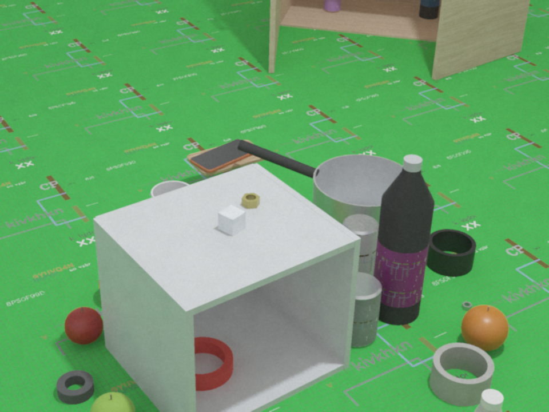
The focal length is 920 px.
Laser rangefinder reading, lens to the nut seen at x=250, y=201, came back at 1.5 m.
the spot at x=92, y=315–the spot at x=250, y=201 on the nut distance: 0.4 m.
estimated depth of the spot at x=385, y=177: 2 m.
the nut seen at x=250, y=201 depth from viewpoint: 1.5 m.
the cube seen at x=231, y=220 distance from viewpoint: 1.4 m.
